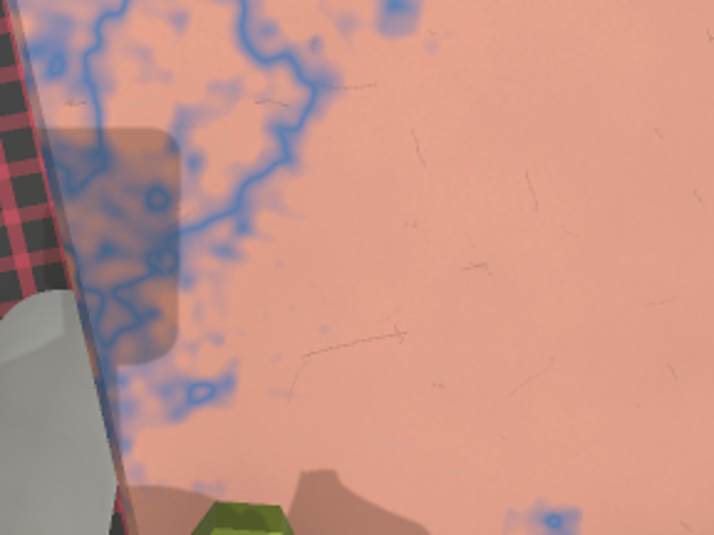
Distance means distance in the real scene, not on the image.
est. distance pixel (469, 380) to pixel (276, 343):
0.033 m
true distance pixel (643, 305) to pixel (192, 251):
0.075 m
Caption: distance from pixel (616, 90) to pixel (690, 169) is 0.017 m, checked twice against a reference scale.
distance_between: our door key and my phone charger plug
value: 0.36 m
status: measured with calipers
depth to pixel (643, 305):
0.232 m
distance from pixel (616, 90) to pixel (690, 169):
0.017 m
